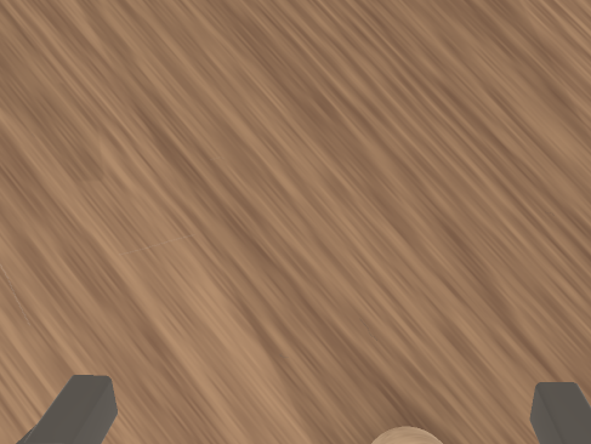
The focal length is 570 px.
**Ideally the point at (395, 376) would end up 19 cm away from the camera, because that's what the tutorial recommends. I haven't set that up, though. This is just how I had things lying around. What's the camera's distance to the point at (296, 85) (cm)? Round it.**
approximately 19 cm

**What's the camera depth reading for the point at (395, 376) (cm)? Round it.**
approximately 16 cm

